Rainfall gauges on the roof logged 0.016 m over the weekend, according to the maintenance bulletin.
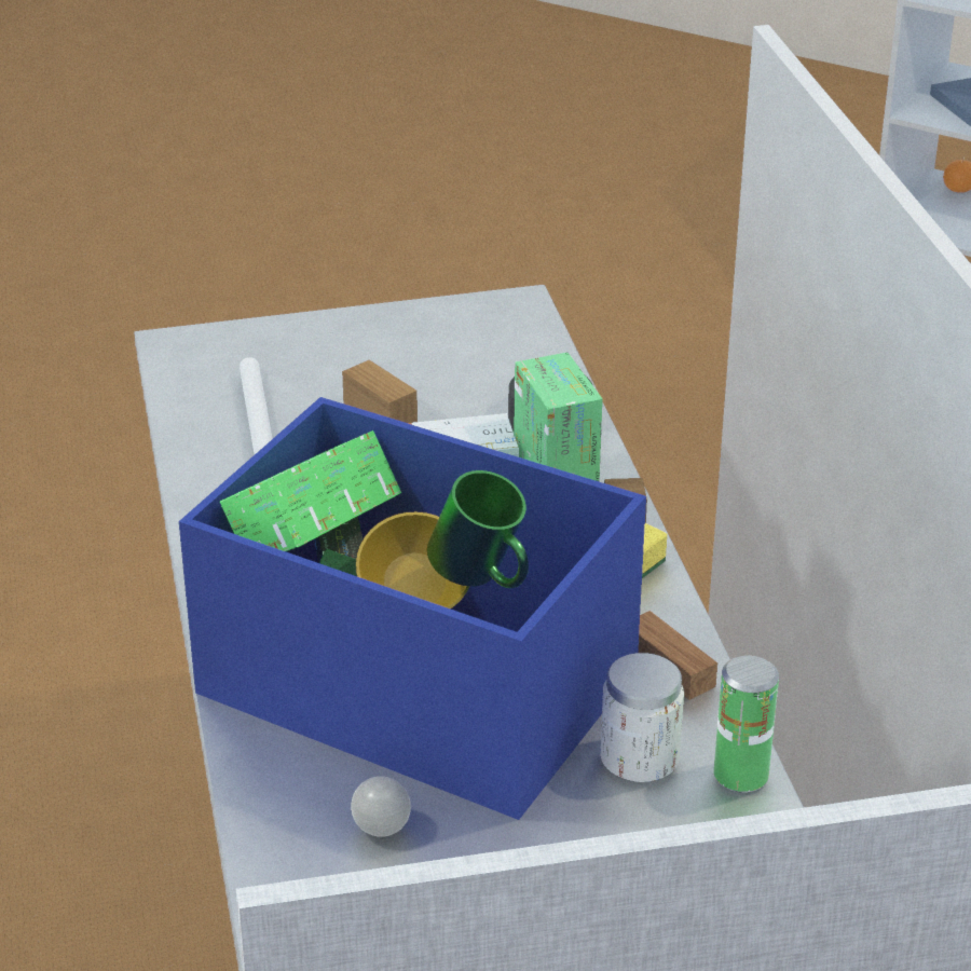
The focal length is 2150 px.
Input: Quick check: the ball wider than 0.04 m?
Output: Yep
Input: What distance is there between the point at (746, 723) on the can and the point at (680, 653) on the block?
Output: 0.19 m
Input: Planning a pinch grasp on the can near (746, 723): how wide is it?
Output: 0.05 m
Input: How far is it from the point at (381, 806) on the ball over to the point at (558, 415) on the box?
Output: 0.55 m
